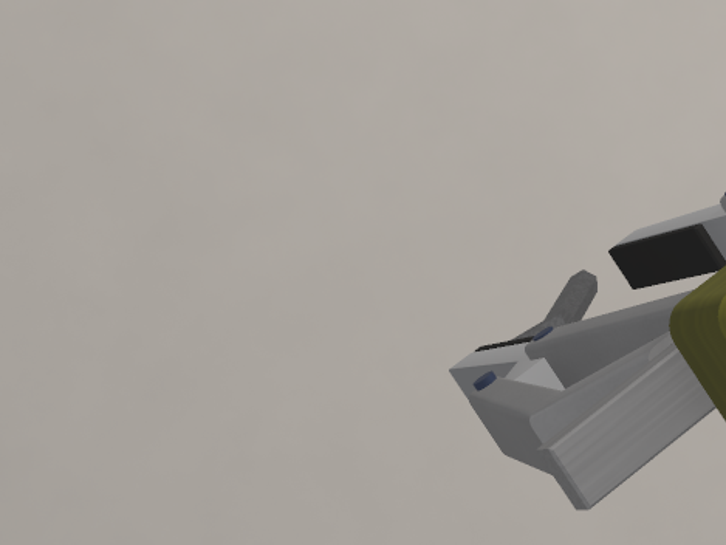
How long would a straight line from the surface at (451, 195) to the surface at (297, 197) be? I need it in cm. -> approximately 9.4 centimeters
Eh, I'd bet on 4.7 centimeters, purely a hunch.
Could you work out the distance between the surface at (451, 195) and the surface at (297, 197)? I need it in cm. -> approximately 9.4 centimeters
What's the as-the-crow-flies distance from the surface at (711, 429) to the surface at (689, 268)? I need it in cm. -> approximately 92.5 centimeters
